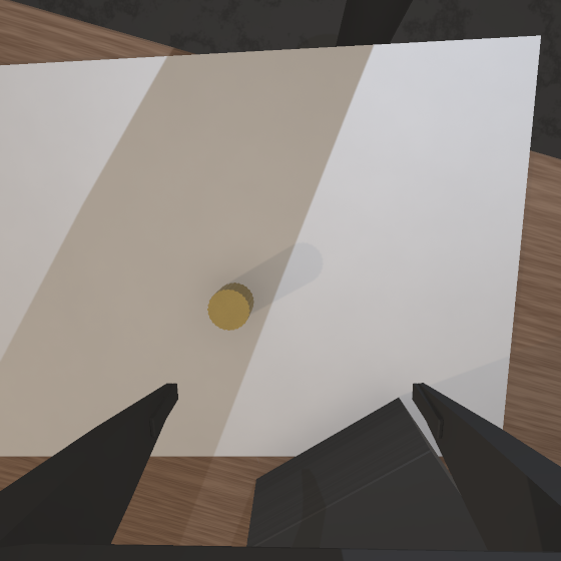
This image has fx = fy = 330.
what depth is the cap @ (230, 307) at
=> 253 mm
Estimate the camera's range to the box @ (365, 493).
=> 230 mm
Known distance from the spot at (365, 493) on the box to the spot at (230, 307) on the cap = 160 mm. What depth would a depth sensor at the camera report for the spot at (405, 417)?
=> 260 mm
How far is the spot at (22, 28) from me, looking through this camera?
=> 248 mm
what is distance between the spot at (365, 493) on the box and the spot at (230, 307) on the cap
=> 160 mm
